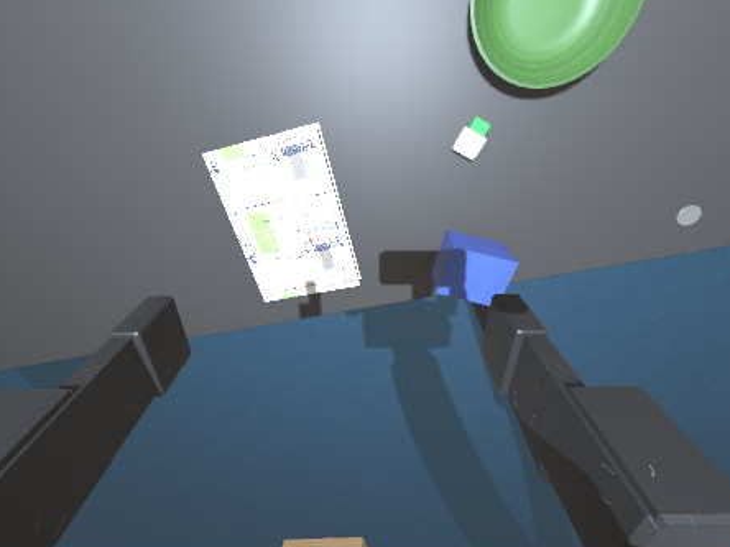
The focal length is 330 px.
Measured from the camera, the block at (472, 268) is 32.2 cm away.
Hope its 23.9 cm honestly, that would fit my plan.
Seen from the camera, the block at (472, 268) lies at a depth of 32.2 cm.
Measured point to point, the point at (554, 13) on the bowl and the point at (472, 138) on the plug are 10.8 cm apart.
